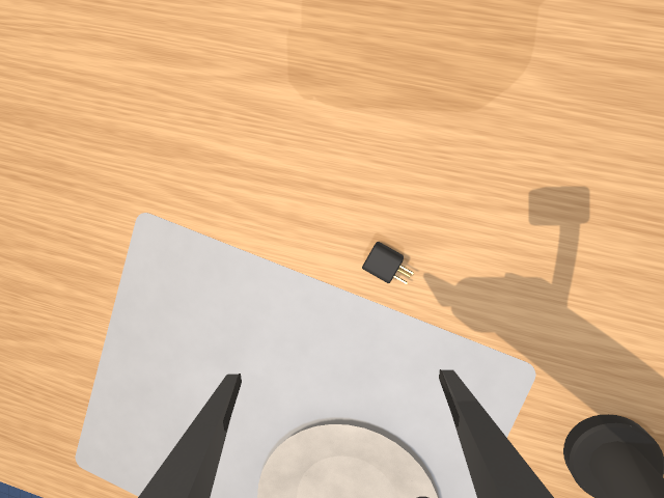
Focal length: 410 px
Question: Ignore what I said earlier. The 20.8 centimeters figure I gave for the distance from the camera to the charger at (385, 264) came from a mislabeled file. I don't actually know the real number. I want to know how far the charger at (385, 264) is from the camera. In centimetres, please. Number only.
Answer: 42.8

